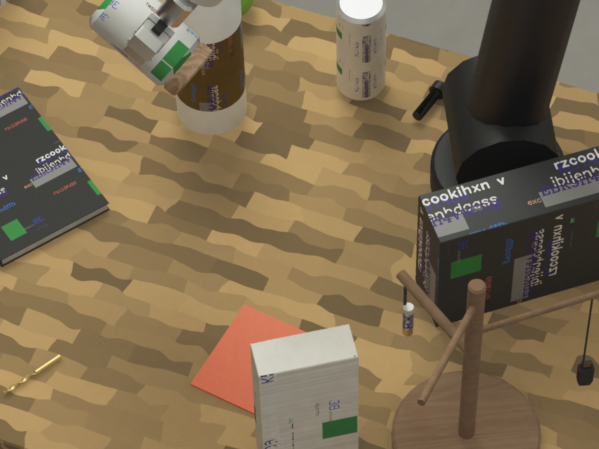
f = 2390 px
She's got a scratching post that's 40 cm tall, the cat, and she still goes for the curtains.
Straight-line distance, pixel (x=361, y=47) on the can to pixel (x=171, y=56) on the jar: 32 cm.
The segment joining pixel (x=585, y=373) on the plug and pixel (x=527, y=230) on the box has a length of 16 cm.
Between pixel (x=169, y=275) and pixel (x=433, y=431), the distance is 33 cm.
